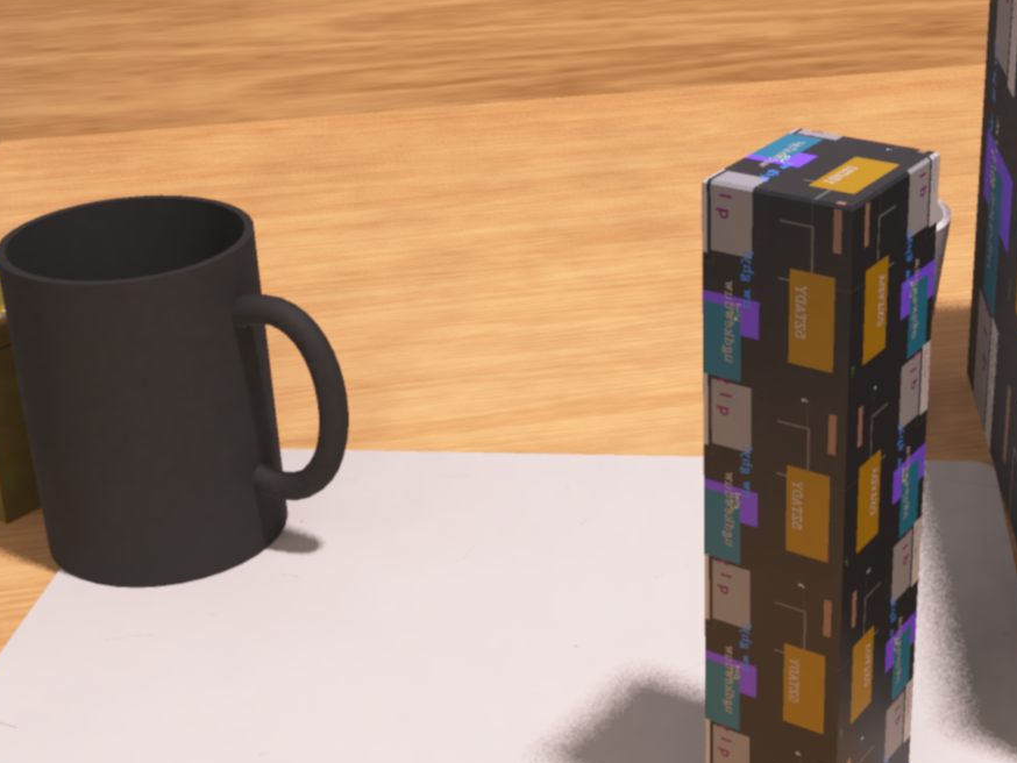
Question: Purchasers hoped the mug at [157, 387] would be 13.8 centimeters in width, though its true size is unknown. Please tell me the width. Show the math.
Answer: Depth ≈ 59.1 cm
Edge pixels: (25, 413), (335, 356)
Size in pixels = √((335 - 25)² + (413 - 356)²) = 315 px
Focal length ≈ 1800 px
True size = depth · size in pixels / focal length = 59.1 · 315 / 1800 = 10.3 cm
